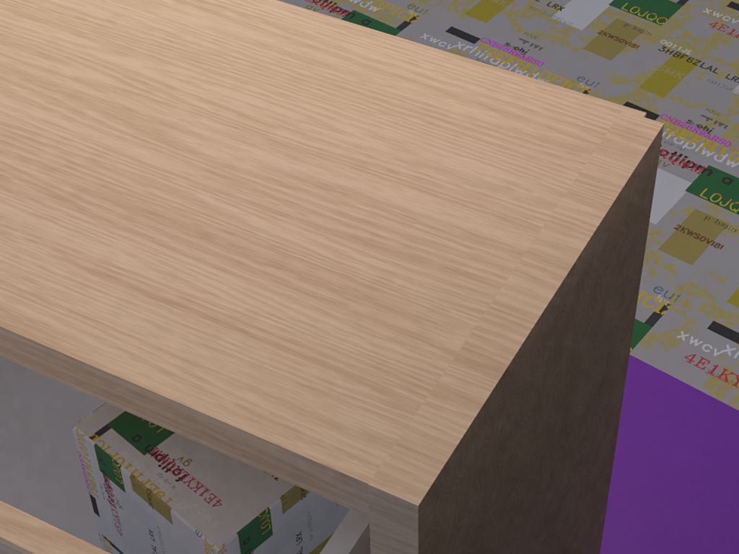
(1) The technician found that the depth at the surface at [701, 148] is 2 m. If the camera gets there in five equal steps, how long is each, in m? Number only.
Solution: 0.4
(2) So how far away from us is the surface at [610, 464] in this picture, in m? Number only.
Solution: 0.679
